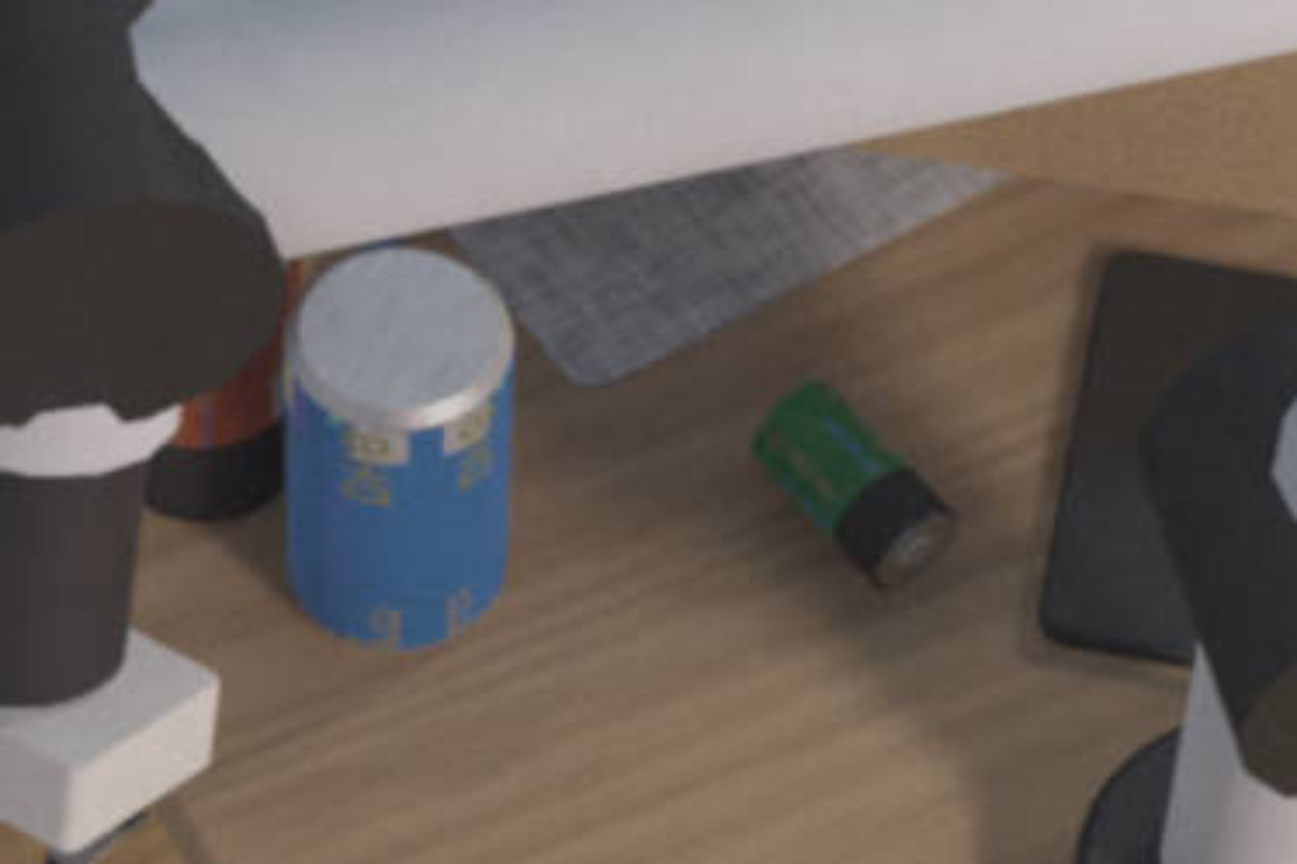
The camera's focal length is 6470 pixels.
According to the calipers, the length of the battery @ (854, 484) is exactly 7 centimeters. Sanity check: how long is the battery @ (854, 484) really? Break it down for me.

True span = 7.0 cm (given)
There's nothing to calculate: the length is 7.0 cm.
